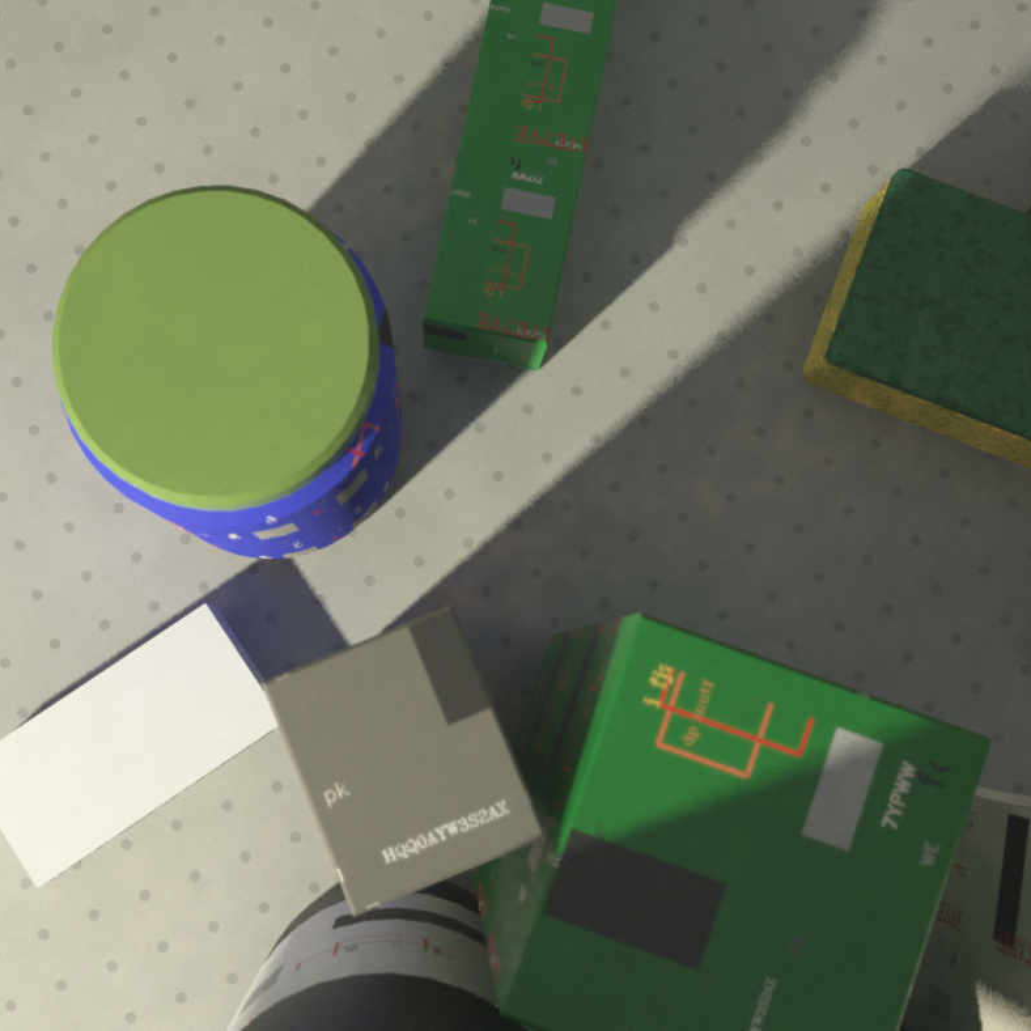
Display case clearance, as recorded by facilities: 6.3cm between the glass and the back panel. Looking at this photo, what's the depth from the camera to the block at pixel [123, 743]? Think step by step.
True size ≈ 8.7 cm
Edges: (0, 827), (250, 659)
Size in pixels = √((250 − 0)² + (827 − 659)²) = 301 px
Focal length ≈ 1560 px
Depth = focal length × true size ÷ size in pixels = 1560 × 8.7 ÷ 301 = 45.1 cm
